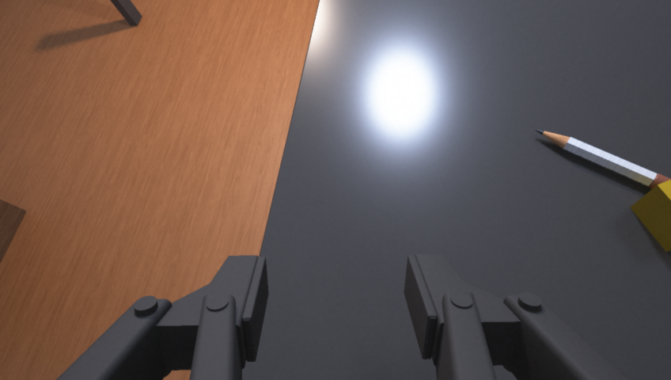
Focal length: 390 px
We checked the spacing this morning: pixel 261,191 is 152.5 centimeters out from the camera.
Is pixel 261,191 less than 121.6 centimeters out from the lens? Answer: no
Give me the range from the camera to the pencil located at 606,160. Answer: 37.7 centimeters
